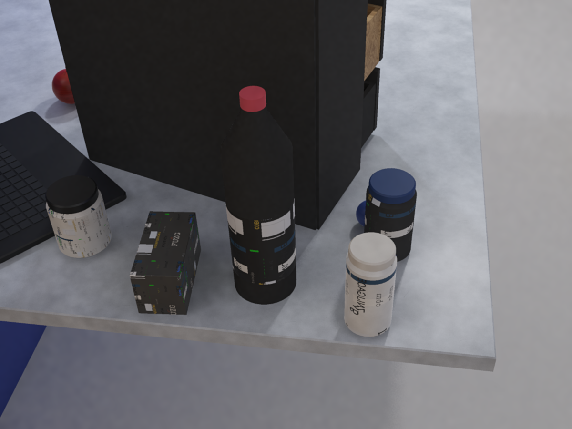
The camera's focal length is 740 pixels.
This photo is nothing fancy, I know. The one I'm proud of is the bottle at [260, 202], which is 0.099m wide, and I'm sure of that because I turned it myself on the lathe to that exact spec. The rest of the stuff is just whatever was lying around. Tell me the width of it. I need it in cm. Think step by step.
Actual span ~ 9.9 cm (your figure)
So the width is 9.9 cm.
